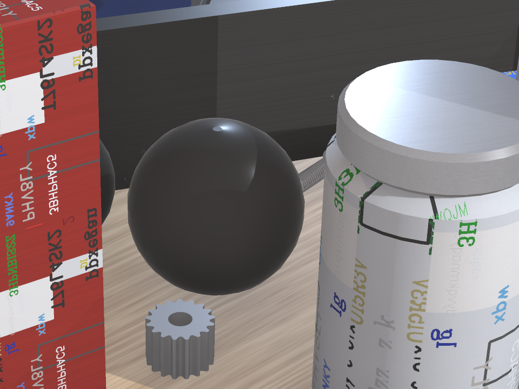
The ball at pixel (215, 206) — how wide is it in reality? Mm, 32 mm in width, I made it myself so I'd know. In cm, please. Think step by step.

Physical size = 3.2 cm, as given
There's nothing to calculate: the width is 3.2 cm.
